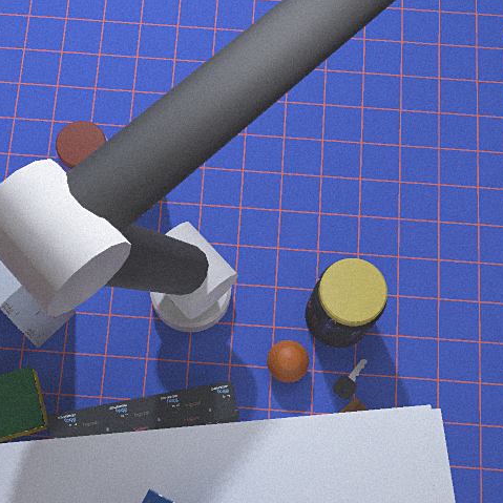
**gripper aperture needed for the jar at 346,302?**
about 3 inches

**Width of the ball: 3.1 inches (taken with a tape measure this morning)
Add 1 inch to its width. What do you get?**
4.1 inches

